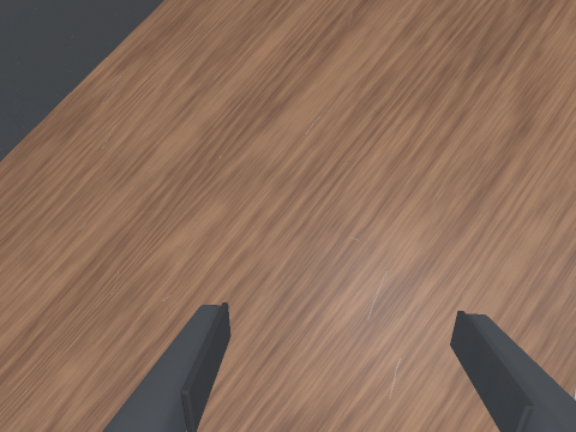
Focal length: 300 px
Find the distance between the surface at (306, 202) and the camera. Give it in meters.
about 0.19 meters
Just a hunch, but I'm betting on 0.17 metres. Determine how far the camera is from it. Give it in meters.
about 0.19 meters
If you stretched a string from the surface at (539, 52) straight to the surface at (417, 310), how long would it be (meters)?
about 0.189 meters
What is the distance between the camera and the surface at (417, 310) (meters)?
about 0.161 meters
